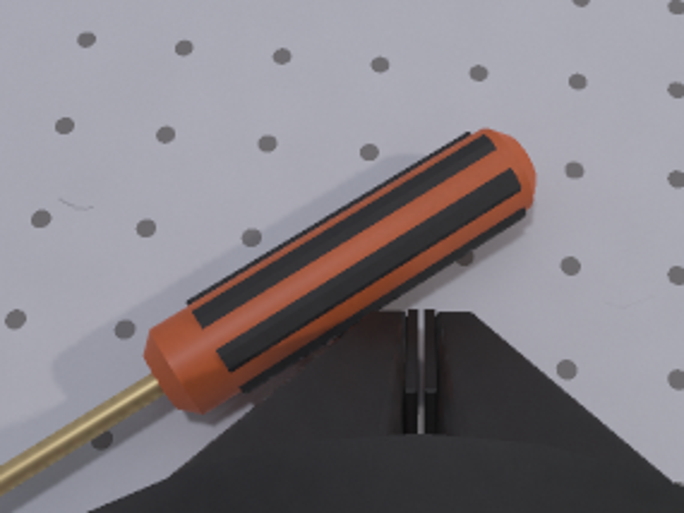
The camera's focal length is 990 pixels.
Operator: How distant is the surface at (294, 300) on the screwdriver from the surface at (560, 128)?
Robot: 6.4 centimeters.
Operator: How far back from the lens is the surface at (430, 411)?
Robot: 13.1 centimeters.
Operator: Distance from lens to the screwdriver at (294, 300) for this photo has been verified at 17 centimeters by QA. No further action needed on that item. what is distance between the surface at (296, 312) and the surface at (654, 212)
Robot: 7.5 centimeters.
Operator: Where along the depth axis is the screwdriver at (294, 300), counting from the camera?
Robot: 17 centimeters.
